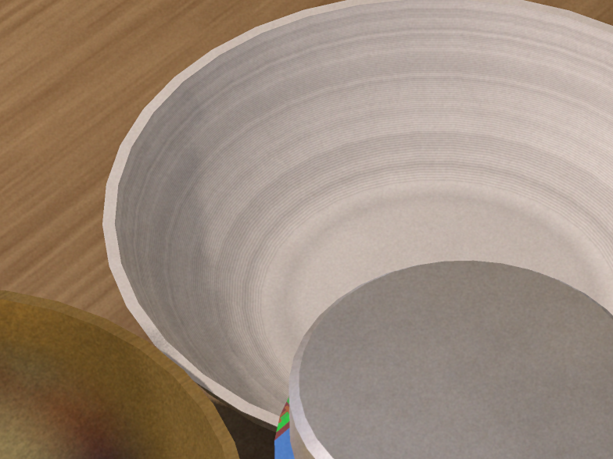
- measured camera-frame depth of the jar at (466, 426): 49.4 cm.
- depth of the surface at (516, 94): 69.7 cm.
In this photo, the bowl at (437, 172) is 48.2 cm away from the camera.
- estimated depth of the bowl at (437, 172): 48.2 cm.
